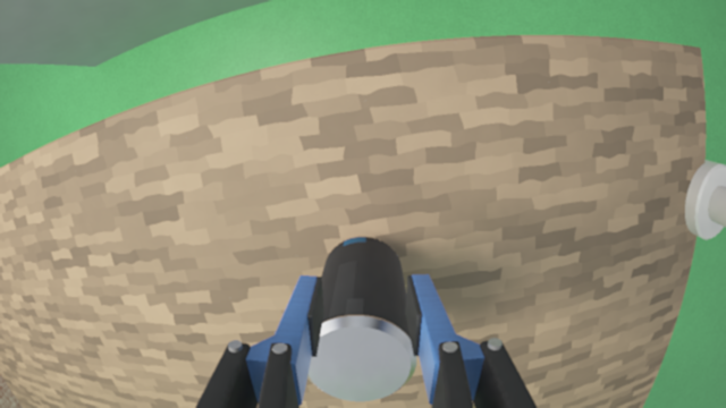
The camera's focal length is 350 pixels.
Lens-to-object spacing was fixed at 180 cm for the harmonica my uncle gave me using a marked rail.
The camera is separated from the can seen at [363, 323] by 16.8 cm.
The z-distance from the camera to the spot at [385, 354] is 17.2 cm.
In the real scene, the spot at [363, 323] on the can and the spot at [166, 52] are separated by 111 cm, point to point.
